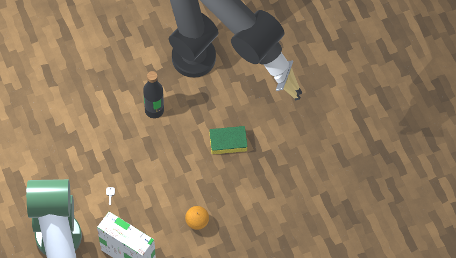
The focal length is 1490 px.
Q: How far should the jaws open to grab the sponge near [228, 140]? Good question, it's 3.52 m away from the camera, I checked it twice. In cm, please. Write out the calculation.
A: Depth ~ 352.0 cm (as stated)
Edge pixels: (227, 127), (229, 152)
Apparent size = sqrt((229 - 227)**2 + (152 - 127)**2) = 25 px
Physical size = depth * apparent size / focal length = 352.0 * 25 / 1490 = 5.9 cm
